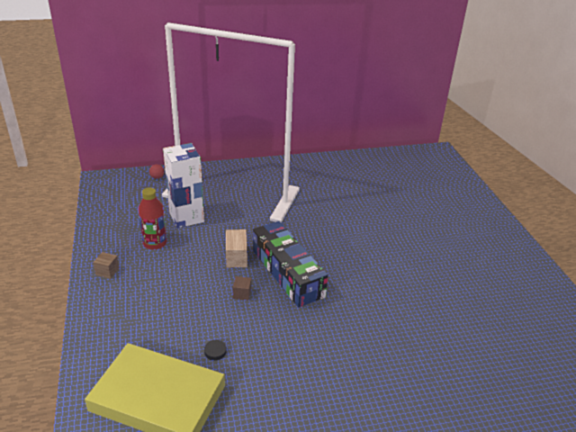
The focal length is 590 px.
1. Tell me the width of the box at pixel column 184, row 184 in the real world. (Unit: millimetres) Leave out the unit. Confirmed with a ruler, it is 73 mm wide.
73
